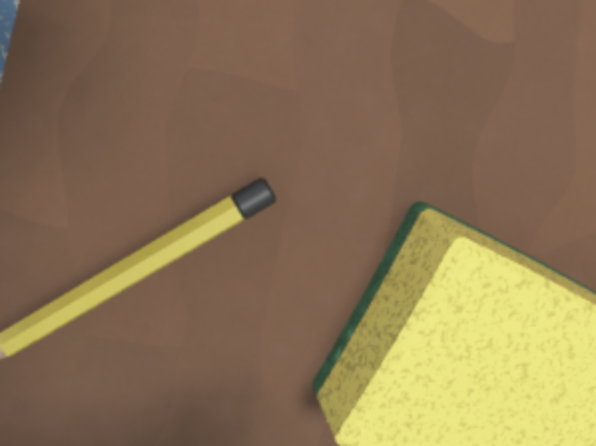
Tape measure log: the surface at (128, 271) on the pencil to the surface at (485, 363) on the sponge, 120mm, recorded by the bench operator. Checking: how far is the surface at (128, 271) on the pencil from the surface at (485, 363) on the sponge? 120mm
